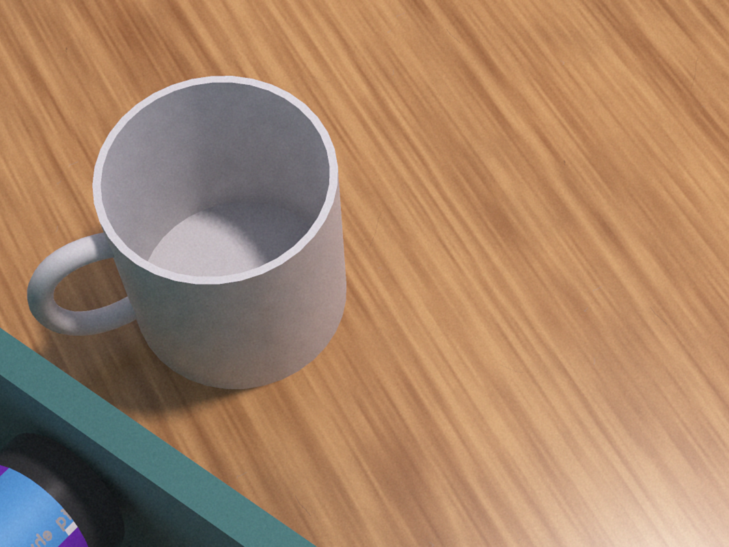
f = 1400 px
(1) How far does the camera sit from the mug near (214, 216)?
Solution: The distance from the camera to the mug near (214, 216) is 61.4 cm.
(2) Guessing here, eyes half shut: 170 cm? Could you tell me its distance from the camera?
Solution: In camera coordinates, the mug near (214, 216) has a depth of 61.4 cm.
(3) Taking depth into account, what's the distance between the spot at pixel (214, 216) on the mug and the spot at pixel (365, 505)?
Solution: The spot at pixel (214, 216) on the mug and the spot at pixel (365, 505) are 14.7 cm apart.
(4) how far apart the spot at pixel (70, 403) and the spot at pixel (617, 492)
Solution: Taking depth into account, the spot at pixel (70, 403) and the spot at pixel (617, 492) are 24.9 cm apart.
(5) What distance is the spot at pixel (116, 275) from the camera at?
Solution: The distance from the camera to the spot at pixel (116, 275) is 60.6 cm.
